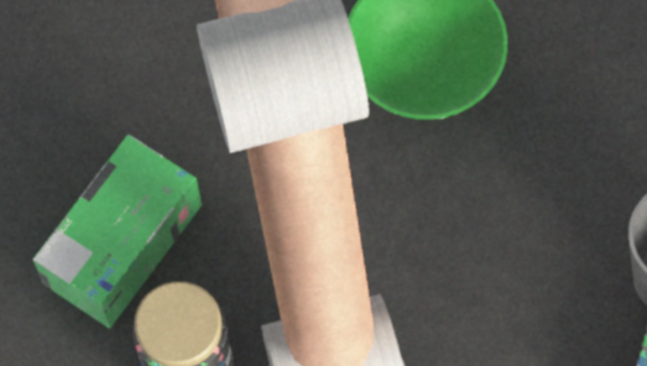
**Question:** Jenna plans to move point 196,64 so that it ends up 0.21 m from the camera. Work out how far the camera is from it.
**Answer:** 2.27 m, roughly.

